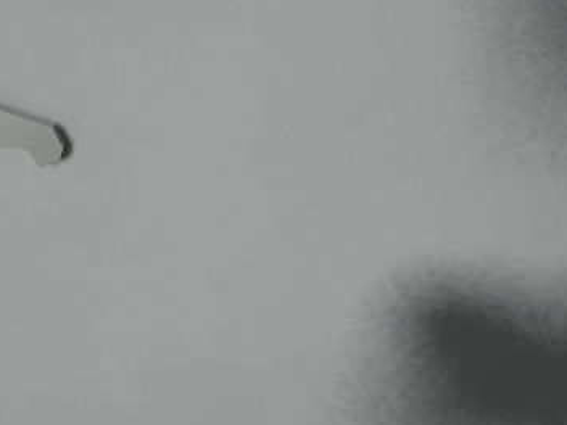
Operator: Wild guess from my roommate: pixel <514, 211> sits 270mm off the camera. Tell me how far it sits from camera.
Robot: That's 166mm.
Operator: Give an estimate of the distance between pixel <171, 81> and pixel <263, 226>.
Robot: Approximately 35mm.
